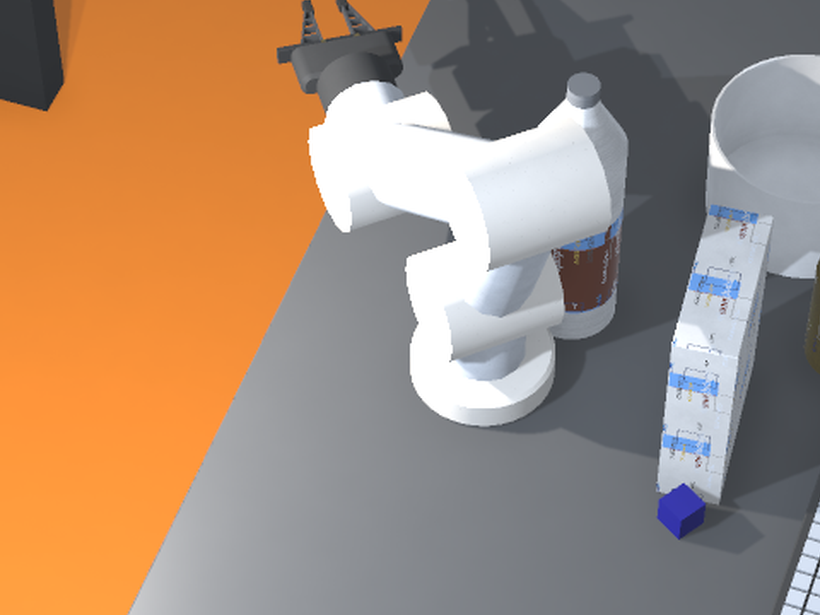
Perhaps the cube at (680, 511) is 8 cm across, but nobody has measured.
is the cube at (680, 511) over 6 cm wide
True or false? False
